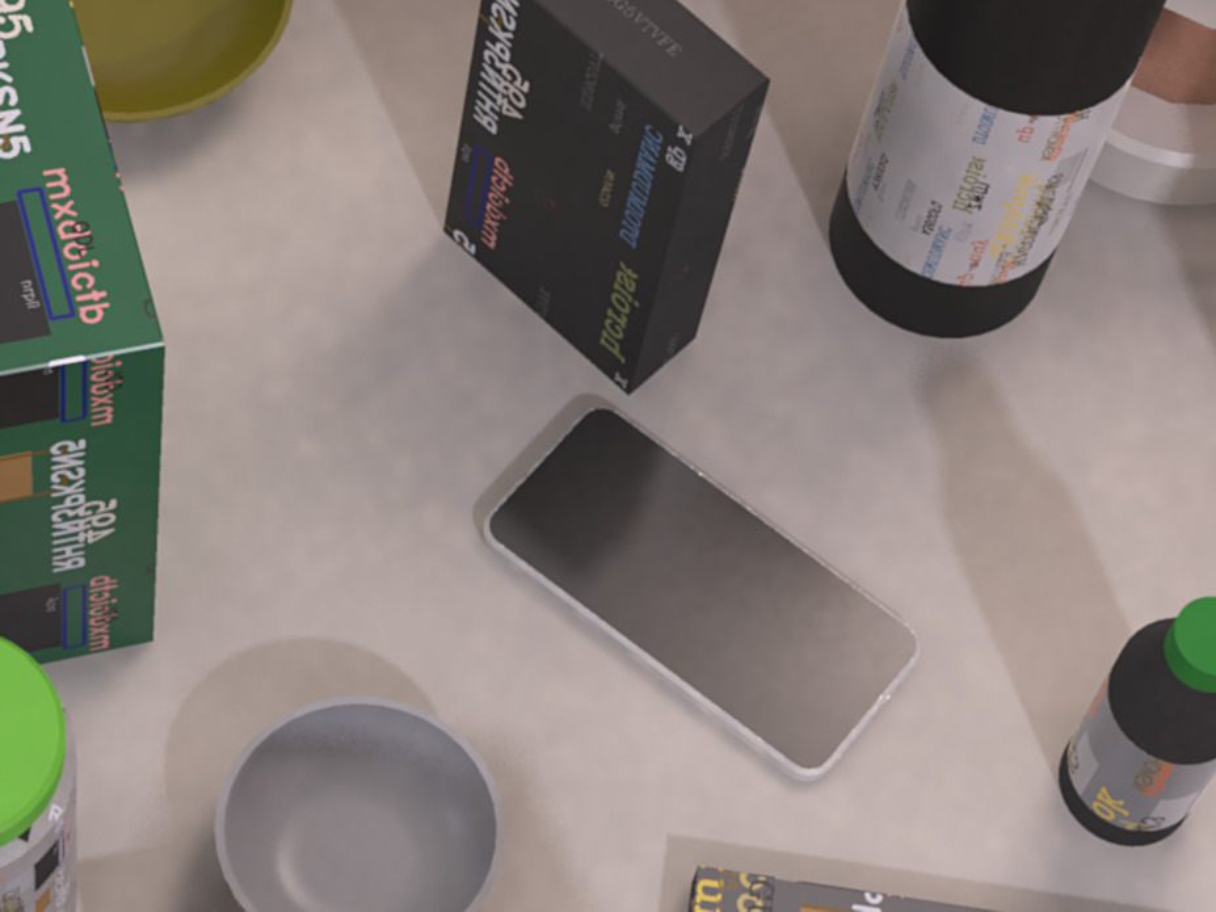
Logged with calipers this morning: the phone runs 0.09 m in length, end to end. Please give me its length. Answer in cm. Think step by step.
True size: about 9.0 cm (your figure)
So the length is 9.0 cm.
